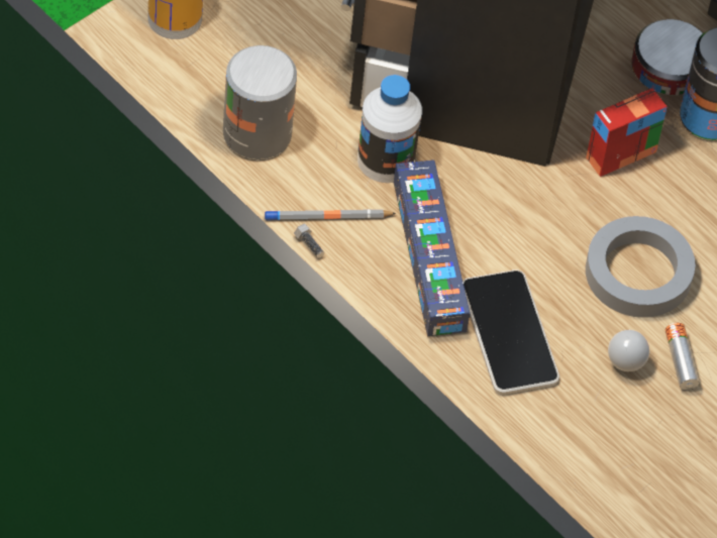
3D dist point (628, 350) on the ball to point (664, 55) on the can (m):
0.4
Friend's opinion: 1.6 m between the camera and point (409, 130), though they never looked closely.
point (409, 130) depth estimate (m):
3.5
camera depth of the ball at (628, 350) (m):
3.4
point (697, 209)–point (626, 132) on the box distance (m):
0.1
